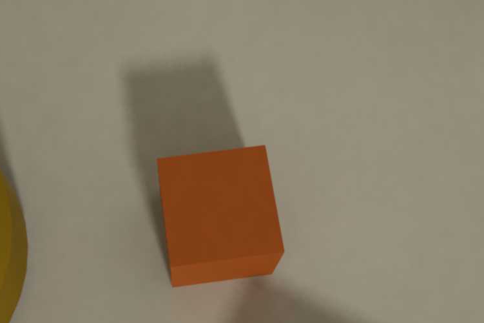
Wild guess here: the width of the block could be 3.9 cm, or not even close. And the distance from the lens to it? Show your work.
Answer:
Actual size: about 3.6 cm
Edge pixels: (164, 223), (276, 208)
Size in pixels = sqrt((276 - 164)^2 + (223 - 208)^2) = 113 px
Focal length: about 760 px
Distance from the camera = focal length * actual size / size in pixels = 760 * 3.6 / 113 = 24.2 cm
